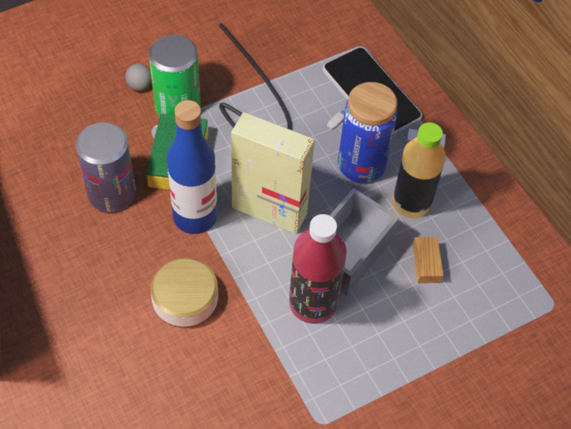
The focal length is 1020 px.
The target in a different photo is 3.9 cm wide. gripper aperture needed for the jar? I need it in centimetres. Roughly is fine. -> 7
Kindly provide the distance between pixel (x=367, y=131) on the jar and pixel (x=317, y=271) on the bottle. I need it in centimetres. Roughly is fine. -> 22
